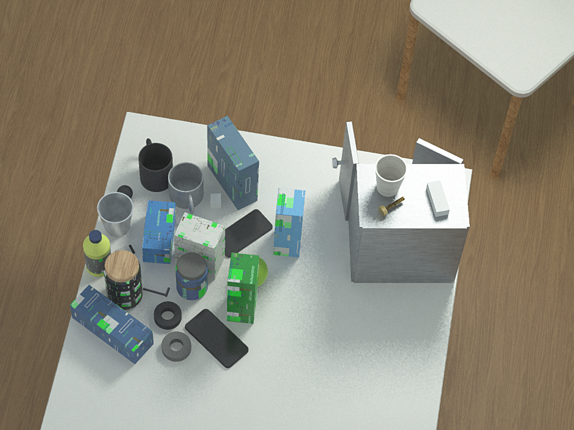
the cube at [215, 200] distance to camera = 3.98 m.
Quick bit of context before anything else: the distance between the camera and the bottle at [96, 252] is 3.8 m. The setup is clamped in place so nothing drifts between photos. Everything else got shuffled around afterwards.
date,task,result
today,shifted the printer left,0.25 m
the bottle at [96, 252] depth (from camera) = 3.8 m.
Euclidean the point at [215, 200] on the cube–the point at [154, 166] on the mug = 0.19 m.
